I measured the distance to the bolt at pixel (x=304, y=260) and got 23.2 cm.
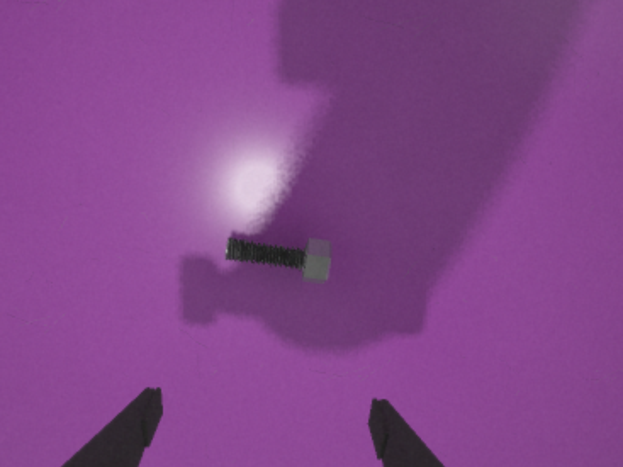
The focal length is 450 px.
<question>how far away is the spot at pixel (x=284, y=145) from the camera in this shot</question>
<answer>23.4 cm</answer>
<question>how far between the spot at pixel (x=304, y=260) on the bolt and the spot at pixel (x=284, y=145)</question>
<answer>6.2 cm</answer>
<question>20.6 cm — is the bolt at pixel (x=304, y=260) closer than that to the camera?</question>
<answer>no</answer>
